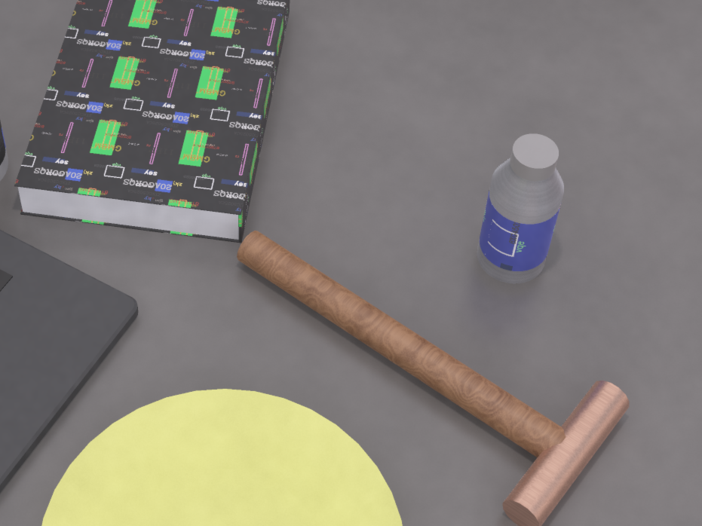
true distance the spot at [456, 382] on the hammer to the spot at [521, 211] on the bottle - 12.1 centimetres.
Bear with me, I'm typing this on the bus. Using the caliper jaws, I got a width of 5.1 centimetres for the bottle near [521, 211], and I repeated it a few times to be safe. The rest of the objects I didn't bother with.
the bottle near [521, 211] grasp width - 5.1 centimetres.
